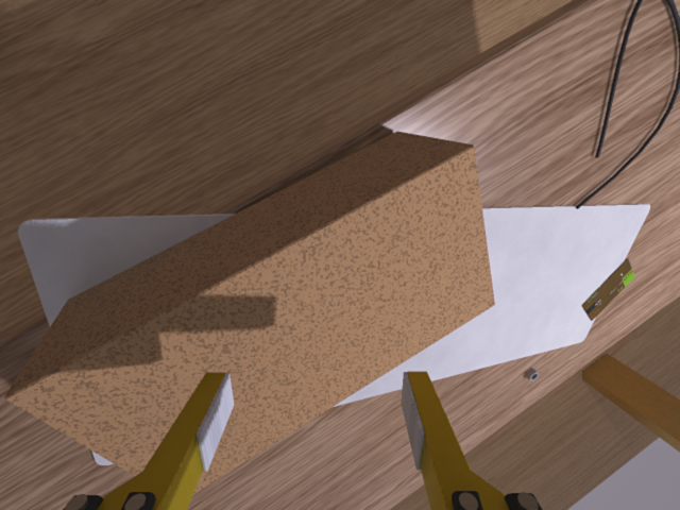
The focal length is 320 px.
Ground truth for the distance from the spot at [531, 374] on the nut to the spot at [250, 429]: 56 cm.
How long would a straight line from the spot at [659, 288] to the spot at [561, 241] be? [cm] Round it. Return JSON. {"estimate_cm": 40}
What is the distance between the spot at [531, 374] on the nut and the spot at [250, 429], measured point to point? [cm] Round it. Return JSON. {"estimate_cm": 56}
